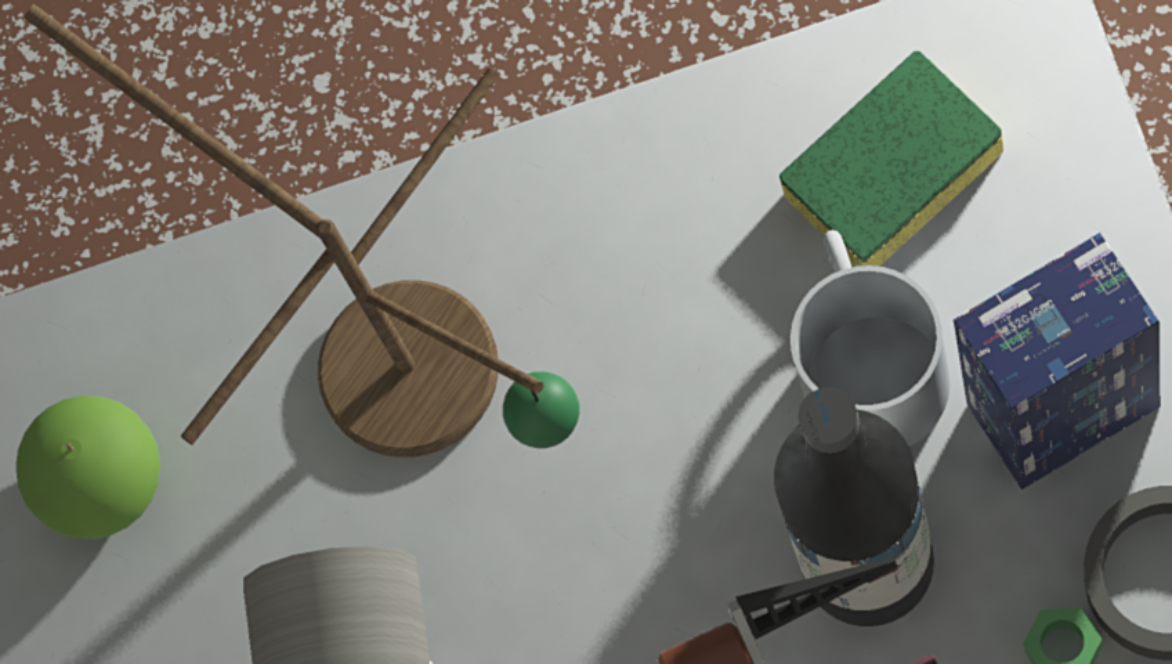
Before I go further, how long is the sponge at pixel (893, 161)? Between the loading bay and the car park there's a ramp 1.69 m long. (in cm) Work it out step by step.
Distance from the camera: about 243.9 cm
Endpoints: (818, 230), (966, 94)
Size in the image = sqrt((966 - 818)^2 + (230 - 94)^2) = 201 px
Focal length: about 4160 px
True size = distance from the camera * size in the image / focal length = 243.9 * 201 / 4160 = 11.8 cm
